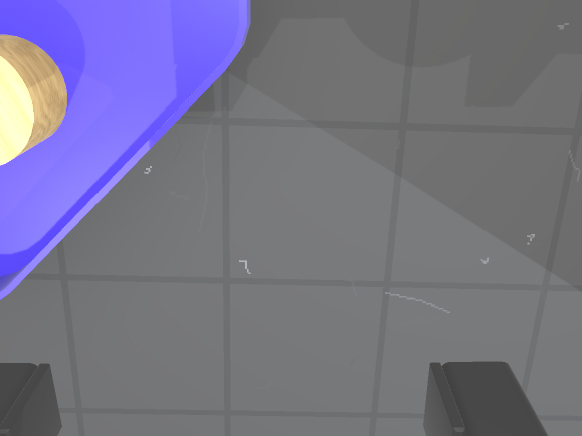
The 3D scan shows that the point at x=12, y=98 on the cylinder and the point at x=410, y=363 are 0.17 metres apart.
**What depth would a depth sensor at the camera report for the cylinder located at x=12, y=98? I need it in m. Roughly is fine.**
around 0.16 metres

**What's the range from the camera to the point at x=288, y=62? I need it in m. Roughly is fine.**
around 0.19 metres

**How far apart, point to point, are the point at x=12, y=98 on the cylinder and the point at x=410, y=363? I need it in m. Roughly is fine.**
0.17 metres

